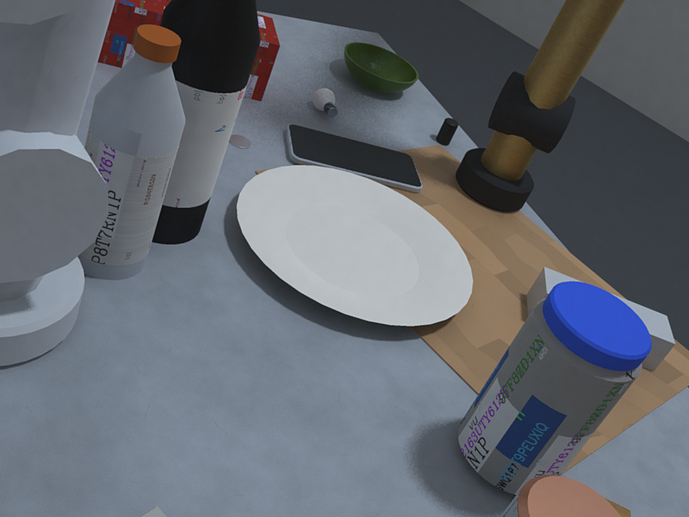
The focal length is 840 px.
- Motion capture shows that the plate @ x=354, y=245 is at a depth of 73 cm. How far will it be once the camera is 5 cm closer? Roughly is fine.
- 68 cm.
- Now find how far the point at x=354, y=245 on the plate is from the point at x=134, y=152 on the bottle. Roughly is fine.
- Approximately 25 cm.
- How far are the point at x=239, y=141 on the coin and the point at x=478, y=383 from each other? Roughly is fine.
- Approximately 33 cm.
